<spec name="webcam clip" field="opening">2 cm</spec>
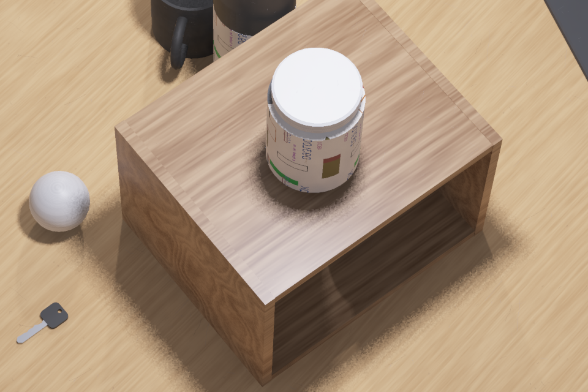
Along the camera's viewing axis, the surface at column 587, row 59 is 227 cm out.
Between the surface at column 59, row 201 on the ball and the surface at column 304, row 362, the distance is 27 cm.
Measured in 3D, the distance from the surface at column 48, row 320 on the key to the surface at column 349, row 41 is 38 cm.
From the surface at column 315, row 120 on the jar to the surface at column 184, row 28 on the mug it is 34 cm.
